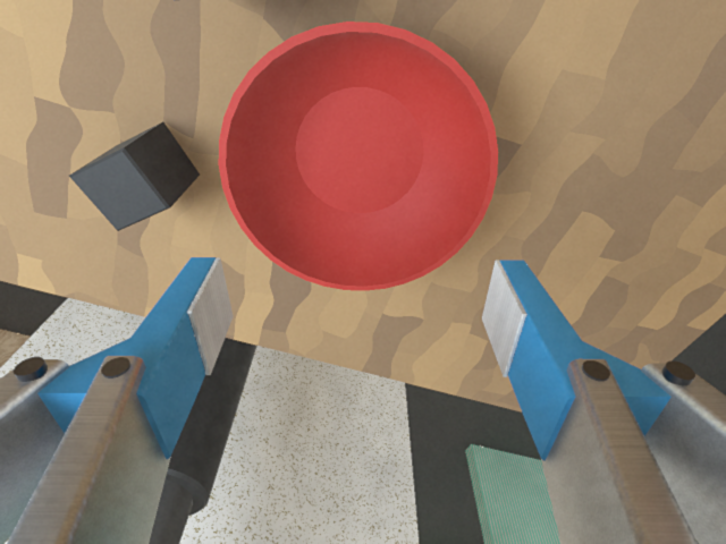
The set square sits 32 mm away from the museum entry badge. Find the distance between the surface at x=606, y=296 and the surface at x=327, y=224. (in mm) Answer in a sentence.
The segment joining the surface at x=606, y=296 and the surface at x=327, y=224 has a length of 178 mm.

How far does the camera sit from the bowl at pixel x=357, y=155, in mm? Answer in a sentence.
Along the camera's viewing axis, the bowl at pixel x=357, y=155 is 202 mm out.

